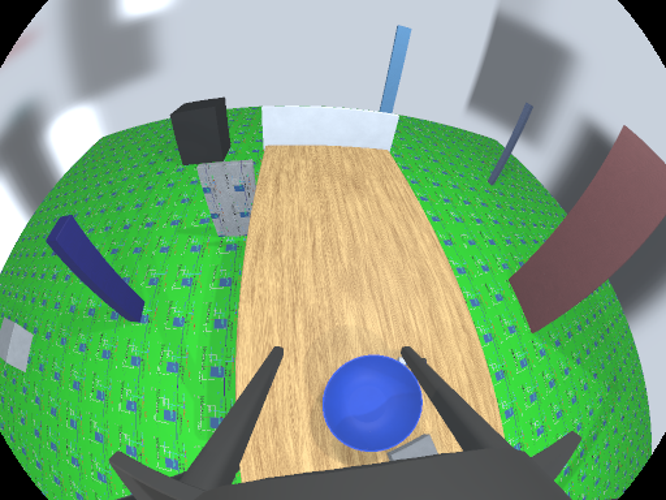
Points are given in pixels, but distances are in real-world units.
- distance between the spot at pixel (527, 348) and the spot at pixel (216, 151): 330.6 cm
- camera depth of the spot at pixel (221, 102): 188.5 cm
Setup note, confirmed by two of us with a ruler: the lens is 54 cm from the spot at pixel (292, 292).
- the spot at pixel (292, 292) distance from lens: 54 cm
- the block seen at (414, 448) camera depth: 31.5 cm
